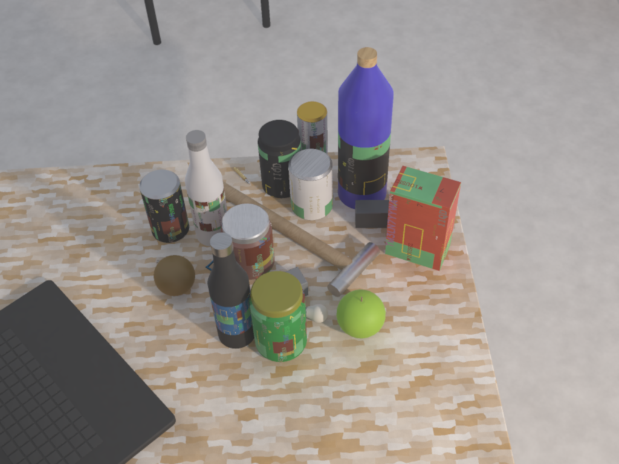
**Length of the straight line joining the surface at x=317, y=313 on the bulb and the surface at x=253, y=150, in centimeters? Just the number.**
123.1

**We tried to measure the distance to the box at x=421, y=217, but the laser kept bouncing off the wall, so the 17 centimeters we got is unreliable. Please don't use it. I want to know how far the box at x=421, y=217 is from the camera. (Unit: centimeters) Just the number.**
126.3

